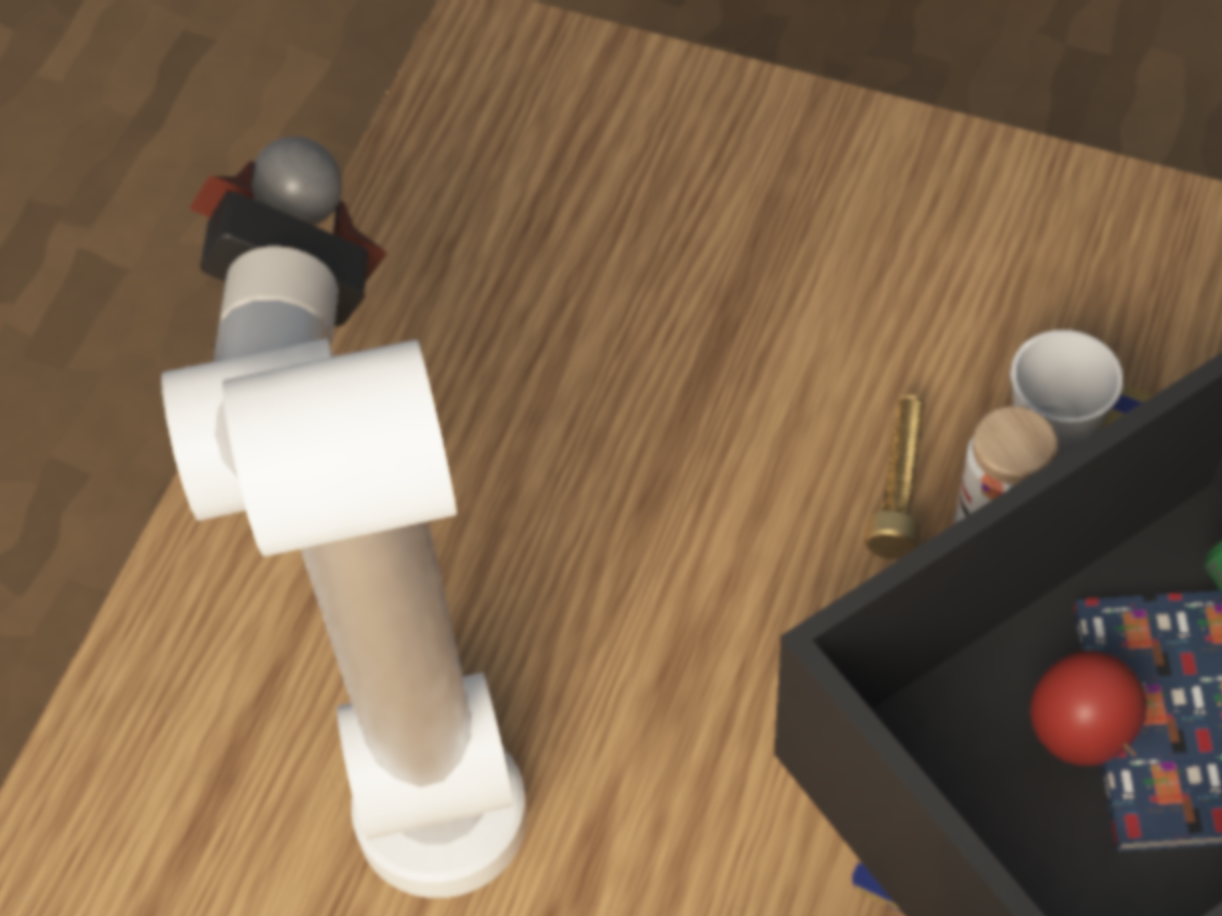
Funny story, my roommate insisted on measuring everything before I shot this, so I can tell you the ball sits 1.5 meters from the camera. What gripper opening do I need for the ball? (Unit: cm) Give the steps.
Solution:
Distance from the camera = 150.0 cm (your figure)
Endpoints: (256, 158), (340, 194)
Size in the image = √((340 - 256)² + (194 - 158)²) = 91 px
Focal length ≈ 2160 px
Actual size = distance from the camera · size in the image / focal length = 150.0 · 91 / 2160 = 6.3 cm
